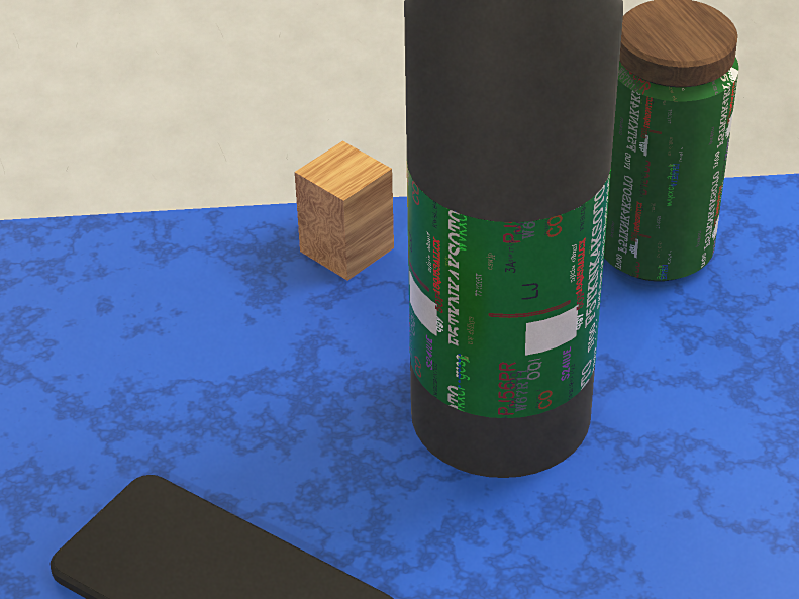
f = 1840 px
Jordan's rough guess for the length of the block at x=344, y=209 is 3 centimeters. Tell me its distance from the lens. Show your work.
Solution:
True span ≈ 7.1 cm
Opposite edges: (341, 143), (350, 278)
Span in pixels = sqrt((350 - 341)^2 + (278 - 143)^2) = 135 px
Distance = focal length * true span / span in pixels = 1840 * 7.1 / 135 = 96.8 cm
